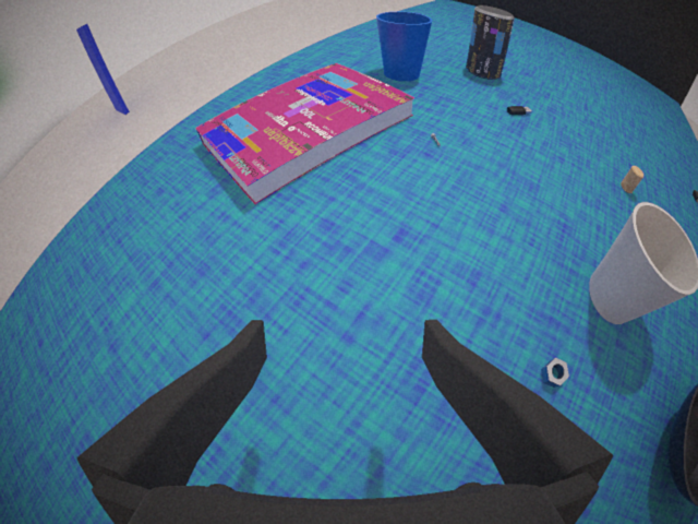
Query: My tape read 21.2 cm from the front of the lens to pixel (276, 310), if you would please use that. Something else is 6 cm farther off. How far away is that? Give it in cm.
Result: That comes to 27.2 cm.
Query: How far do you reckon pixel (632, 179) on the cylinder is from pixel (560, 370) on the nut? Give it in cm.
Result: Straight line: 25.2 cm.
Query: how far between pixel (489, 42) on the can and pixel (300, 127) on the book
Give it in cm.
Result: I get 29.8 cm.
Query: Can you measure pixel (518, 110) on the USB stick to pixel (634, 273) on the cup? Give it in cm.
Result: Straight line: 26.5 cm.
